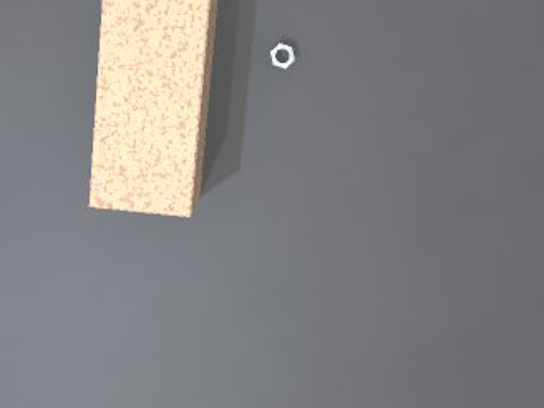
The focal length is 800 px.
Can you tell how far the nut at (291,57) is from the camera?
35 cm
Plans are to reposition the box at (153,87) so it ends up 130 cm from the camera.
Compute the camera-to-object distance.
31 cm
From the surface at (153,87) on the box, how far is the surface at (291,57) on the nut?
7 cm
